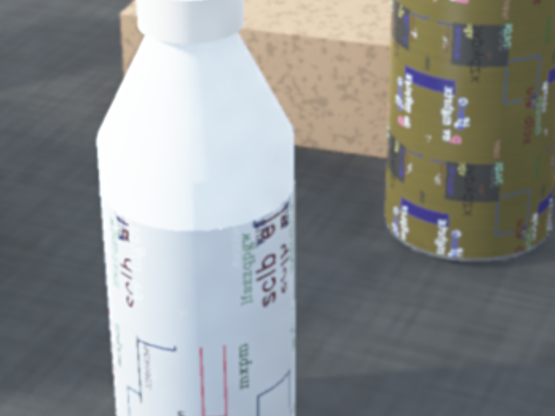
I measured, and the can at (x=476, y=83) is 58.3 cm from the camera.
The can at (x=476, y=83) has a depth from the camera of 58.3 cm.
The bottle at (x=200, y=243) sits 46.2 cm from the camera.
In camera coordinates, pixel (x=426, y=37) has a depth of 58.3 cm.
